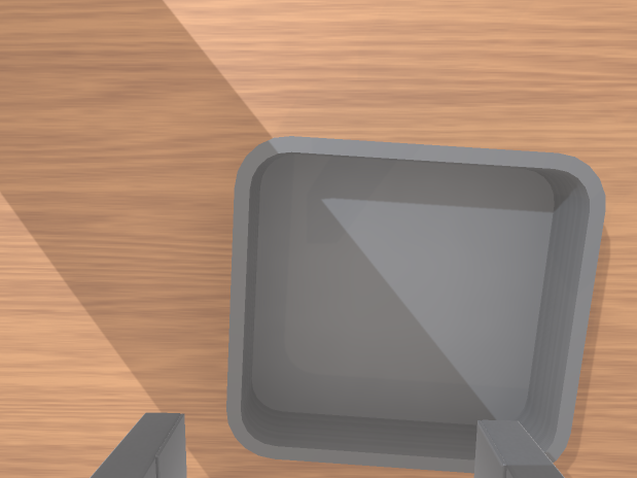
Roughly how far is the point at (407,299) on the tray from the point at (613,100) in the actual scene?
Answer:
Close to 4.2 in.
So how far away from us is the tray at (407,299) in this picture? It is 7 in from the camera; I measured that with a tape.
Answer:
No need to estimate: it's 7 in.
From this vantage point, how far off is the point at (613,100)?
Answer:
Depth: 6.6 in.
